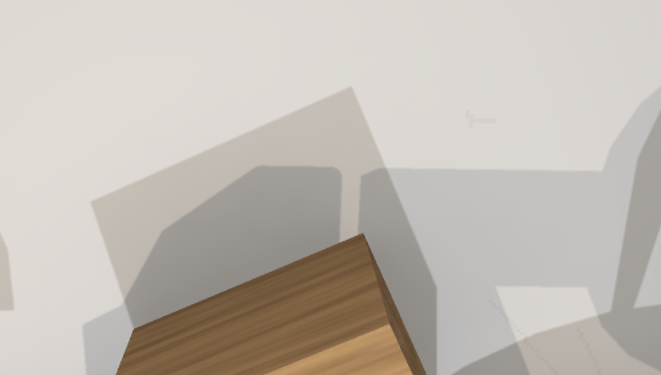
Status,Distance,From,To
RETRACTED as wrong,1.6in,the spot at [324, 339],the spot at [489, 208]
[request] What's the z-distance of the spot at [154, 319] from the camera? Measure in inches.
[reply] 5.4in.
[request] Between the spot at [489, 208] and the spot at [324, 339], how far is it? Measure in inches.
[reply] 1.8in.
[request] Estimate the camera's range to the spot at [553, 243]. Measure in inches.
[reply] 5.4in.
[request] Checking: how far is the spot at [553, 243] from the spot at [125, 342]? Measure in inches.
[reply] 3.3in.
